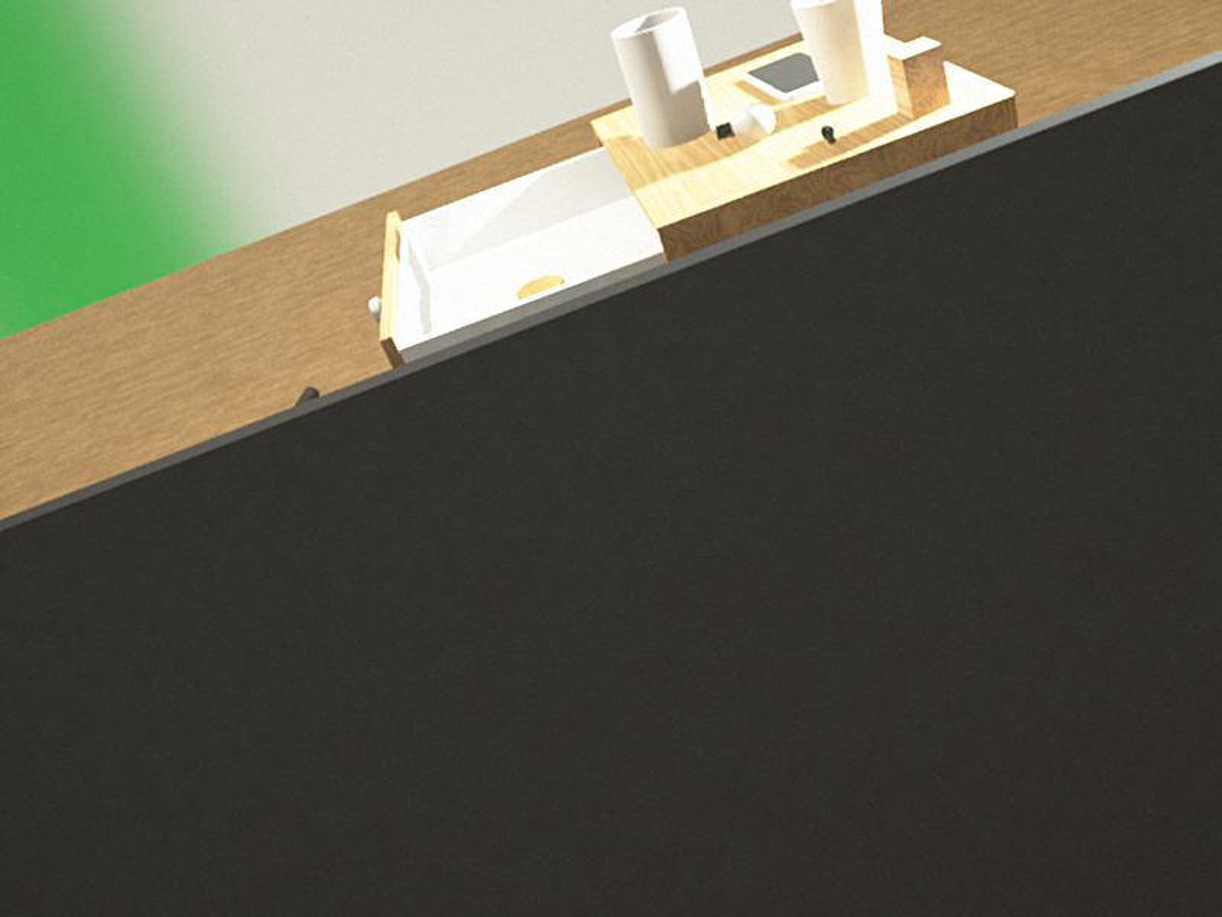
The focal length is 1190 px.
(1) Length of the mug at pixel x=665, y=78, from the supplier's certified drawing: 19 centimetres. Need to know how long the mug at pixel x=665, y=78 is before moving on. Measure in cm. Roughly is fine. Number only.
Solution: 19
